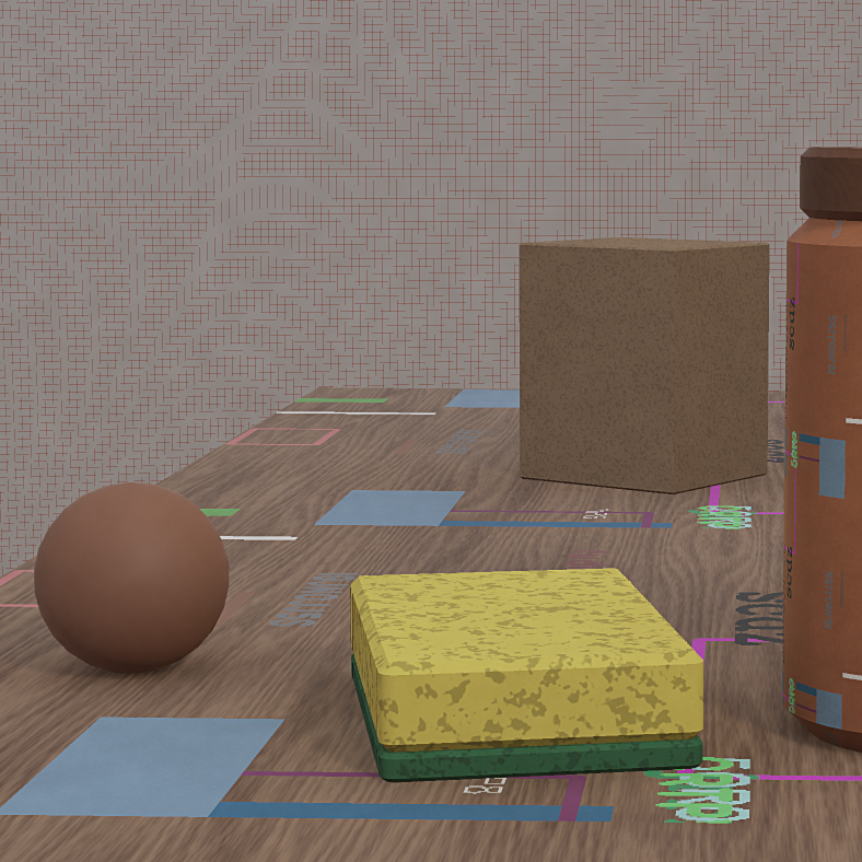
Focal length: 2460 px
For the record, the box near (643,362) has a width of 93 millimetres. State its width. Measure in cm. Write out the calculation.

Actual size = 9.3 cm (given)
Answer: 9.3 cm
